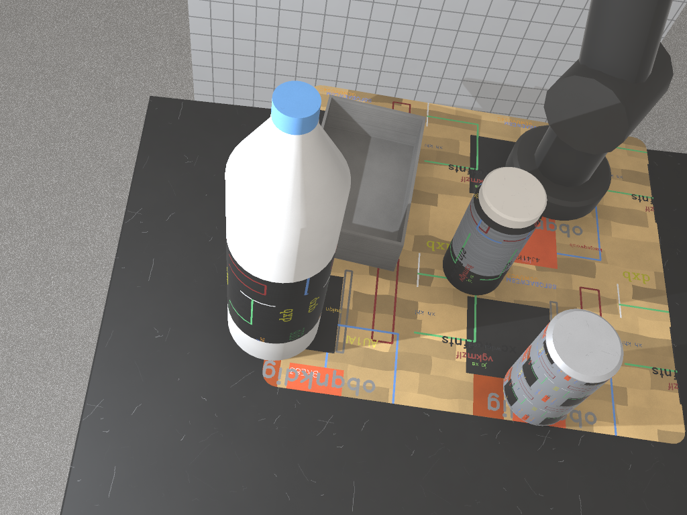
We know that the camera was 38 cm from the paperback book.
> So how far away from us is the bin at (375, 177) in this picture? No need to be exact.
82 cm
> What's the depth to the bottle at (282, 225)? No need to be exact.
50 cm
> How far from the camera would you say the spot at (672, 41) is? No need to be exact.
243 cm
